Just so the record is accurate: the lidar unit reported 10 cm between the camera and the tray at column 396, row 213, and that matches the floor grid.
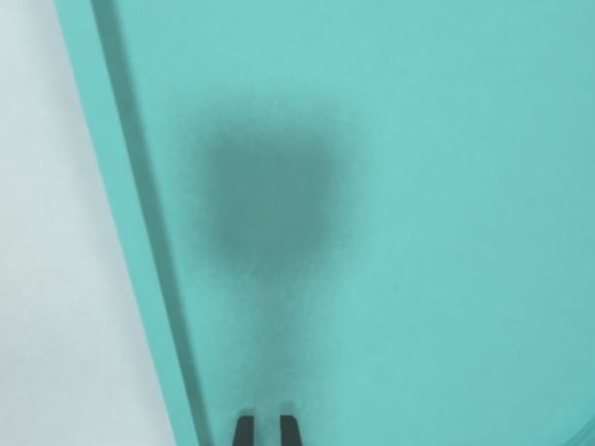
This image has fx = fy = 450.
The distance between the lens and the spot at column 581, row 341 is 15.5 cm.
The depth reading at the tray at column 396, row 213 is 10 cm.
